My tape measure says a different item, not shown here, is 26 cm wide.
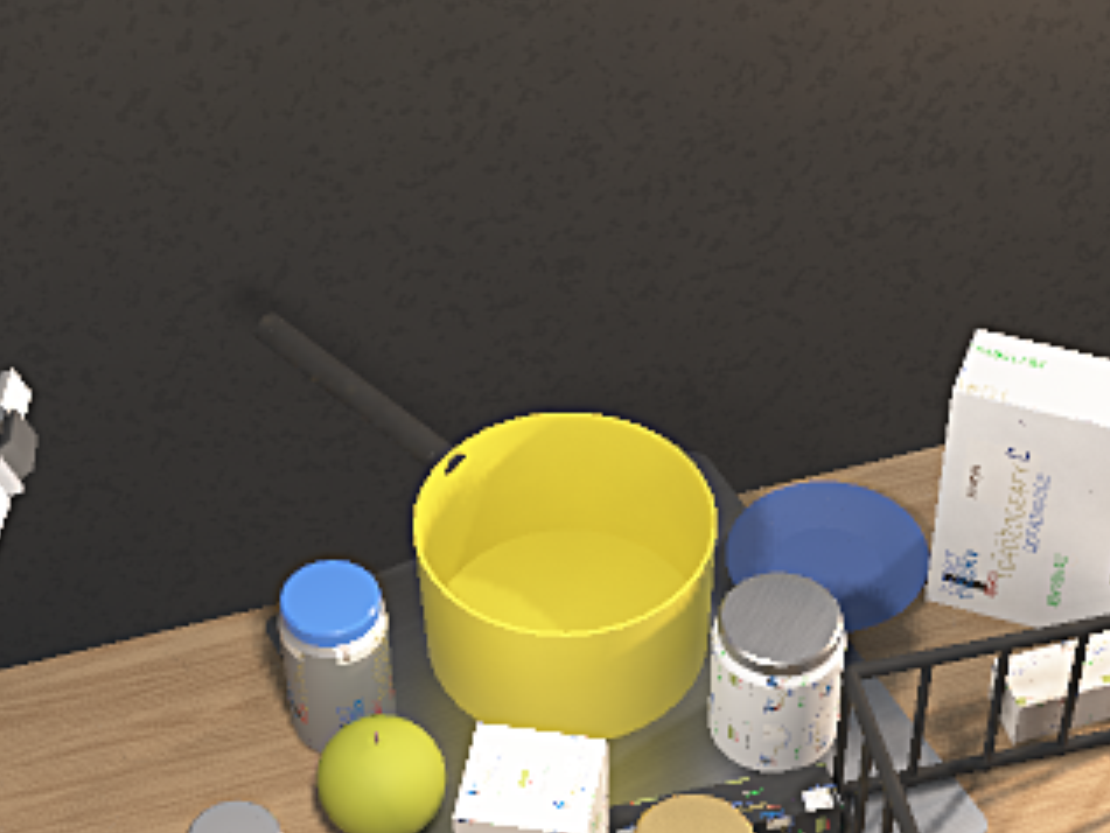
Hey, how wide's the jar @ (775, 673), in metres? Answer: 0.08 m
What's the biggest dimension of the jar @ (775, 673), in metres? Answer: 0.13 m
